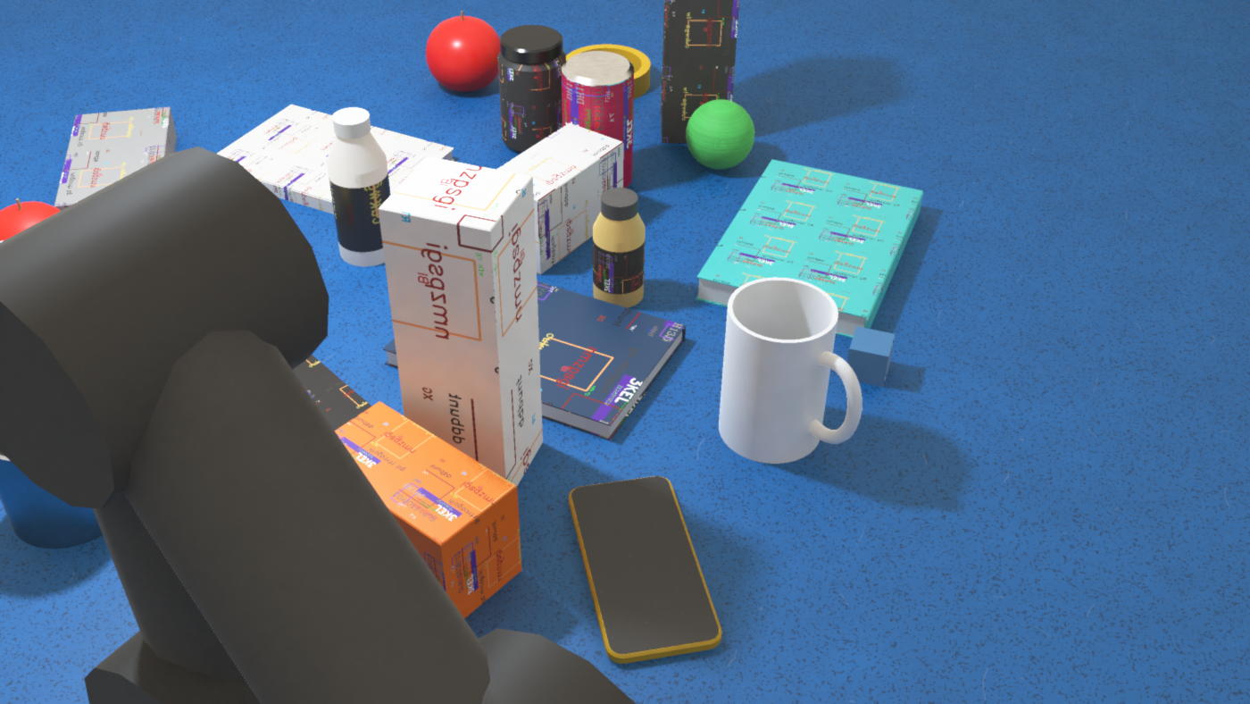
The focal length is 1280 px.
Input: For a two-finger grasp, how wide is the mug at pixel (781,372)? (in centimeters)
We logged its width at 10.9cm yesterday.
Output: 10.9cm
